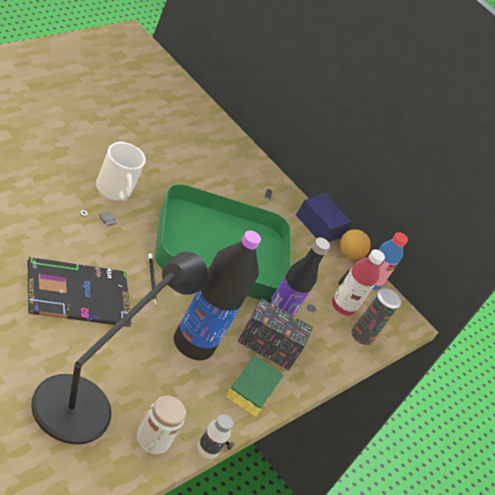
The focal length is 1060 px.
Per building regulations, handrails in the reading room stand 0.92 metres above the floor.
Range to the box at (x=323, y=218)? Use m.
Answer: 2.4 metres.
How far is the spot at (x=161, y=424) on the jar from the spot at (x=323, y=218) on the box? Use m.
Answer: 0.8 metres.
